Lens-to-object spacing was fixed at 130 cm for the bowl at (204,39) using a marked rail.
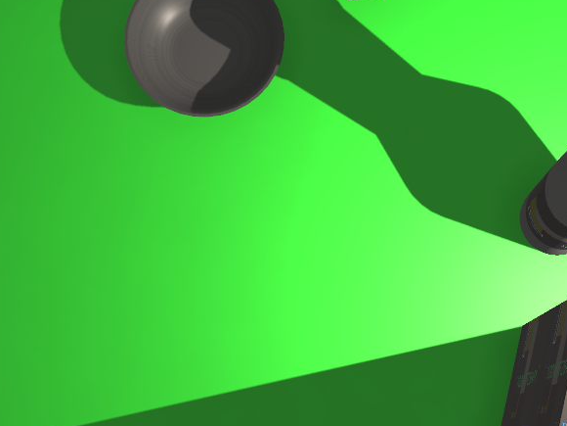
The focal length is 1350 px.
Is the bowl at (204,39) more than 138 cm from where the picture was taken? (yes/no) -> no
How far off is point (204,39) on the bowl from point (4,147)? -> 22 cm
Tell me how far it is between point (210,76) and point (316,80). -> 10 cm
